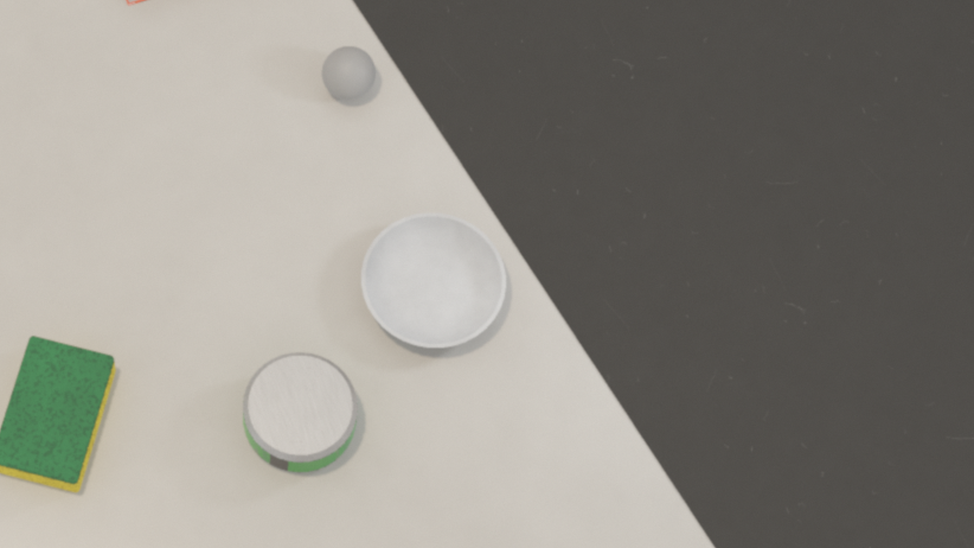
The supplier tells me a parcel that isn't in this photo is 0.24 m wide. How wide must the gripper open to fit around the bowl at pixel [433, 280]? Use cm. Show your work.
Depth ~ 182.6 cm
Edge pixels: (361, 279), (505, 279)
Size in the image = 505 - 361 = 144 px
Focal length ~ 2400 px
True size = depth * size in the image / focal length = 182.6 * 144 / 2400 = 11.0 cm
